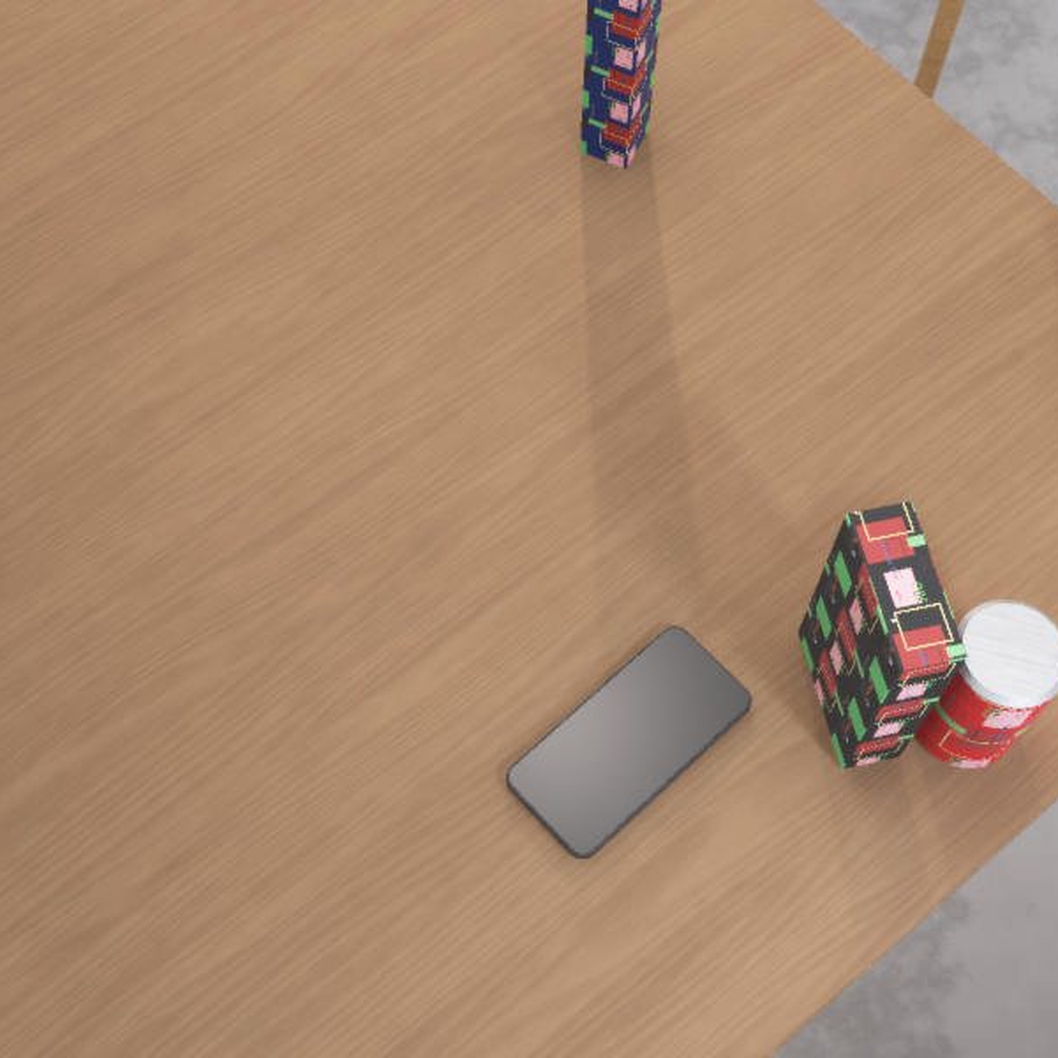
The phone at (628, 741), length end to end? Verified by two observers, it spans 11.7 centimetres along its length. 11.7 centimetres
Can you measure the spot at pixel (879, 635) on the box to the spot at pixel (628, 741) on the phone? About 15.2 centimetres
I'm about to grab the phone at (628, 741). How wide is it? About 5.6 centimetres
